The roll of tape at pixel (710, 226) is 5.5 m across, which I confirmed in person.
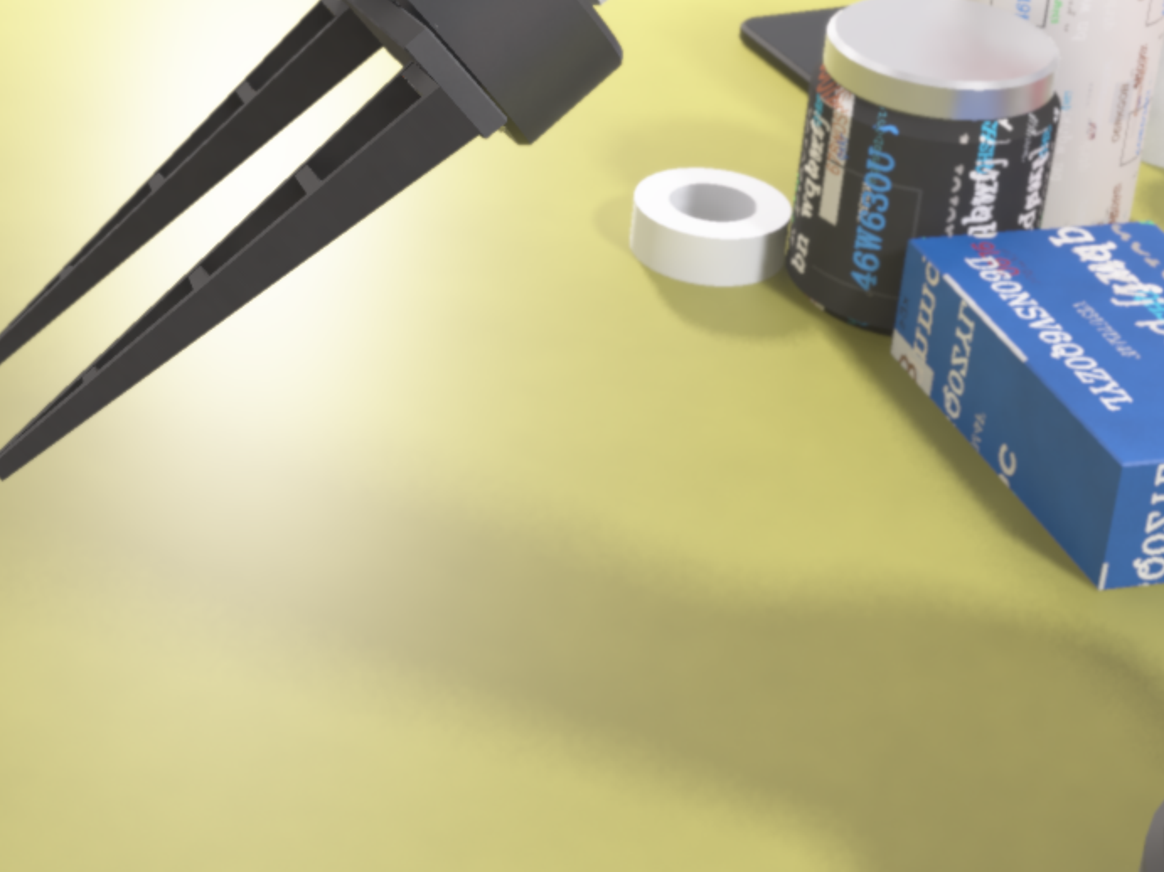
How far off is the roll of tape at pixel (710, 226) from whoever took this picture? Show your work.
5.5 m can't be right, so I'll go by the picture.
Real size ≈ 5.5 cm
Edges: (632, 217), (787, 237)
Size in pixels = sqrt((787 - 632)^2 + (237 - 217)^2) = 156 px
Focal length ≈ 3240 px
Distance = focal length * real size / size in pixels = 3240 * 5.5 / 156 = 114.2 cm
